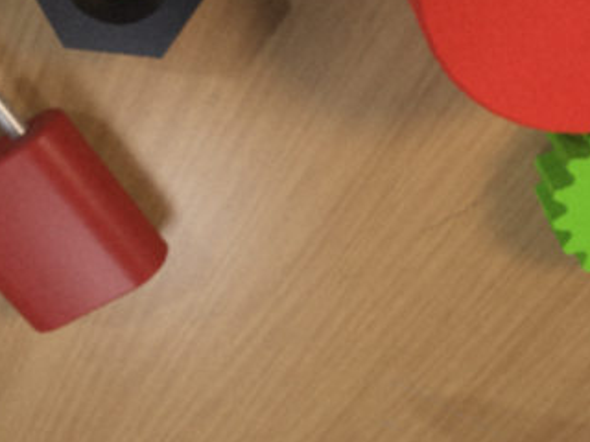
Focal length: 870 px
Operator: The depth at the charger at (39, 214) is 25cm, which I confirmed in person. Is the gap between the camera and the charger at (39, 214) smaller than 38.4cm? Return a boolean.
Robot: True
